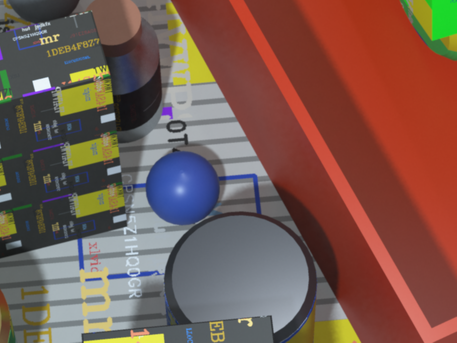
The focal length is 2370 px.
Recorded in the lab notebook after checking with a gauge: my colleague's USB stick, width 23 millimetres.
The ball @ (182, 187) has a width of 39 millimetres.
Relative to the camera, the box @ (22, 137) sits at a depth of 1157 millimetres.
